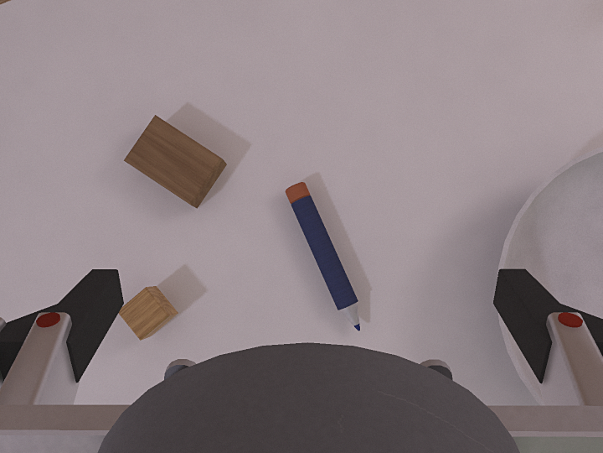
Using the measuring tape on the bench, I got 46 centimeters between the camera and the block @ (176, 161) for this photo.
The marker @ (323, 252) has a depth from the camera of 46 centimeters.
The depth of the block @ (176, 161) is 46 centimeters.
